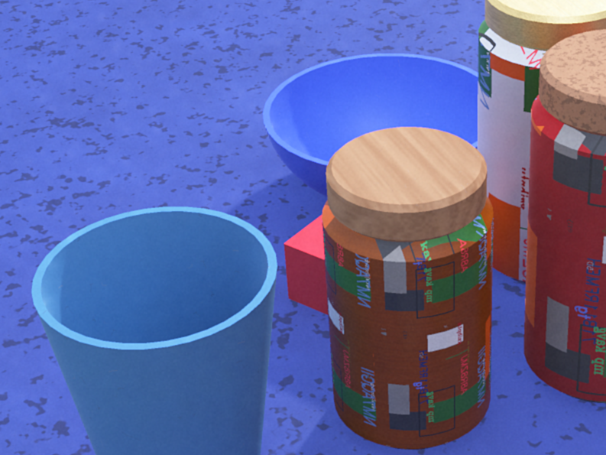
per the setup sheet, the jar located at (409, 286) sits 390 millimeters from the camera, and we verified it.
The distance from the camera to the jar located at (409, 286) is 390 millimeters.
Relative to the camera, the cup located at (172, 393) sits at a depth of 379 millimeters.
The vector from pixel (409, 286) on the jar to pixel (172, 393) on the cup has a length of 72 millimeters.
